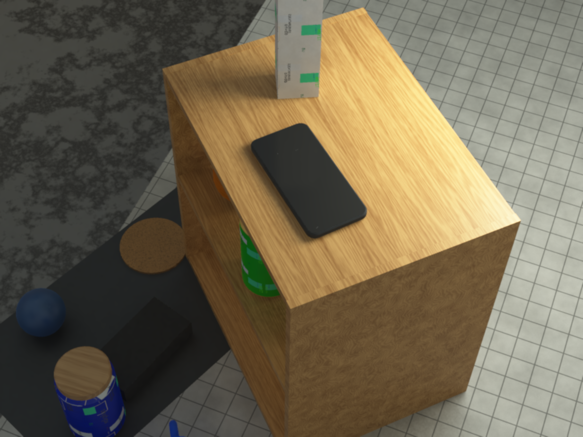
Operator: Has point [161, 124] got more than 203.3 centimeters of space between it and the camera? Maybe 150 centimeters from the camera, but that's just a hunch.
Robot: Yep.
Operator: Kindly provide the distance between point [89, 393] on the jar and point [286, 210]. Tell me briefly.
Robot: Looks like 35.3 centimeters.
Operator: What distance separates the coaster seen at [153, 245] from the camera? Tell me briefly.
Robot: 149.5 centimeters, roughly.
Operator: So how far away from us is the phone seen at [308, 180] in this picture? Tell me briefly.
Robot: The depth is 107.5 centimeters.
